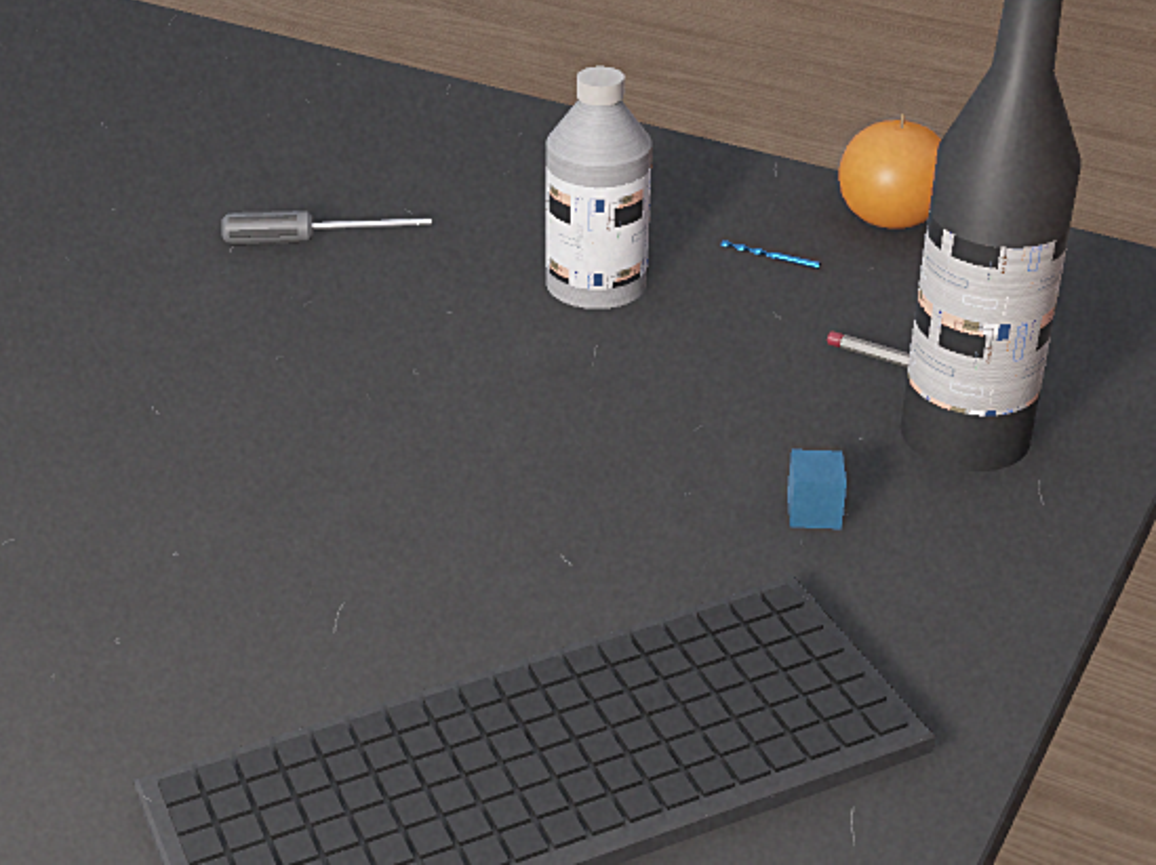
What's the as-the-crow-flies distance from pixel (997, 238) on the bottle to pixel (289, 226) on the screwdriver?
0.512 metres
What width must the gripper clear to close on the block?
0.031 metres
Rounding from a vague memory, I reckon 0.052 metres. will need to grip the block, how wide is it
0.031 metres
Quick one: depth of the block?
1.023 metres
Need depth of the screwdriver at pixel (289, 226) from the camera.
1.299 metres
